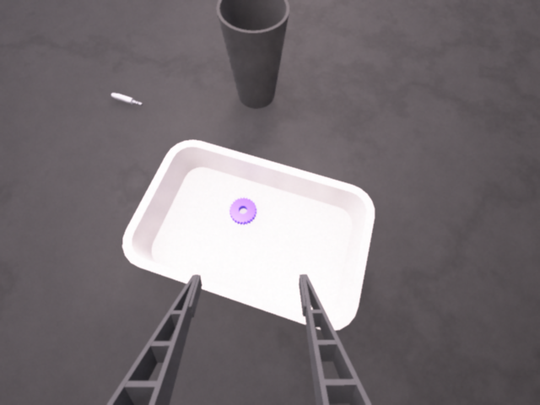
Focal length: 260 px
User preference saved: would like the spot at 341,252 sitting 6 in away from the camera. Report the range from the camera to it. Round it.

11 in

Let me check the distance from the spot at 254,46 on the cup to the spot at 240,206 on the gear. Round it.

6 in

